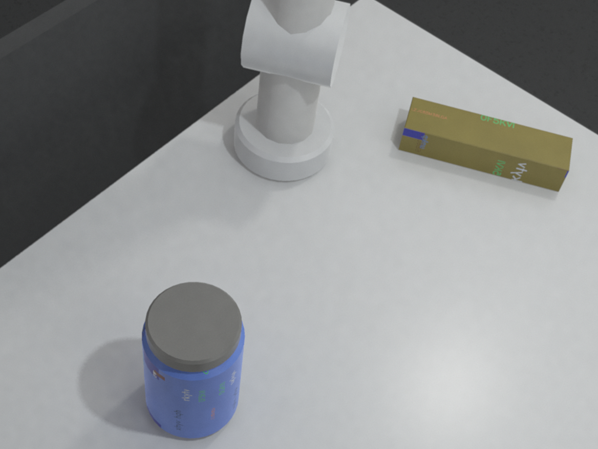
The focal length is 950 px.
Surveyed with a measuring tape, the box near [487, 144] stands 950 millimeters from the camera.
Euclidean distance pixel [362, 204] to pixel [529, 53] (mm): 1462
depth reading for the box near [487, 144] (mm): 950
